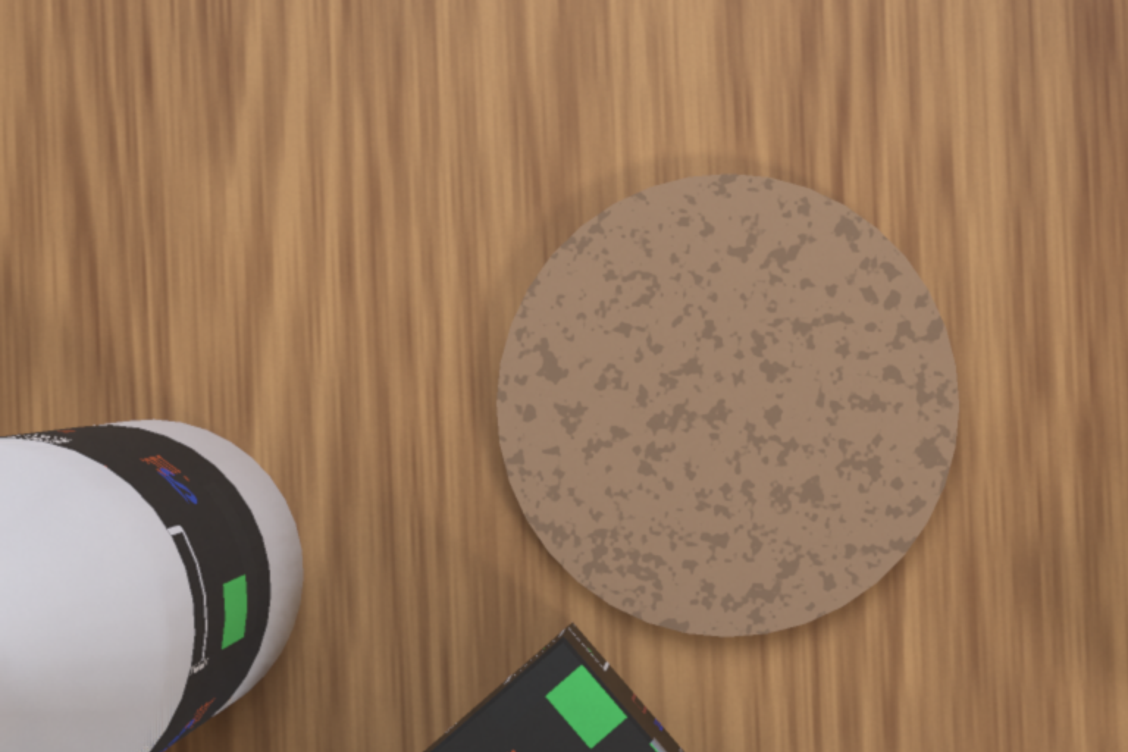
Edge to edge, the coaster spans 9 centimetres.
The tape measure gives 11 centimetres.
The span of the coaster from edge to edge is 11 centimetres.
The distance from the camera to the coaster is 72 centimetres.
